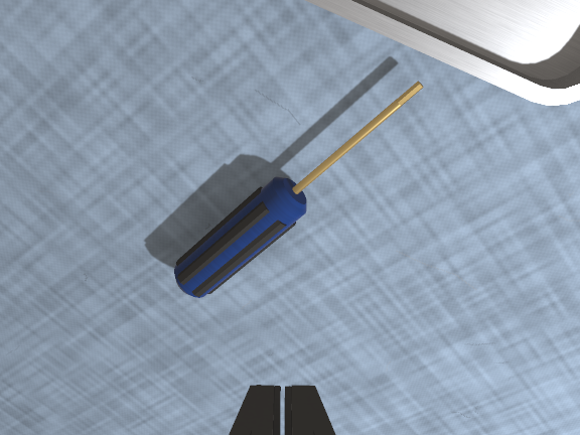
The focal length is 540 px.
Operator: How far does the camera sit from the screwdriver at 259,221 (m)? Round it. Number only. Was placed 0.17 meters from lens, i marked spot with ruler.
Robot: 0.17
